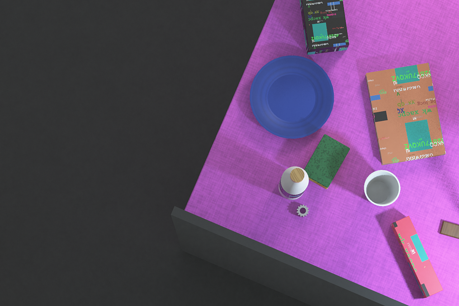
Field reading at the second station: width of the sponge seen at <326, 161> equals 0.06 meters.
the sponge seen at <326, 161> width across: 0.06 meters
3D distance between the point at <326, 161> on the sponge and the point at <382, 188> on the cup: 0.13 meters
